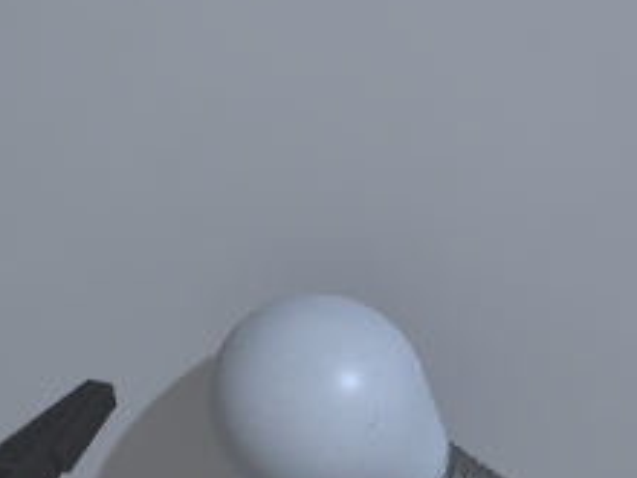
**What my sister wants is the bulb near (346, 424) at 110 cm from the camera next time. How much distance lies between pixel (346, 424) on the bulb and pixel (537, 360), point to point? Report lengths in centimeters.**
approximately 4.8 cm

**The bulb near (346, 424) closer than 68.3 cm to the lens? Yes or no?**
yes

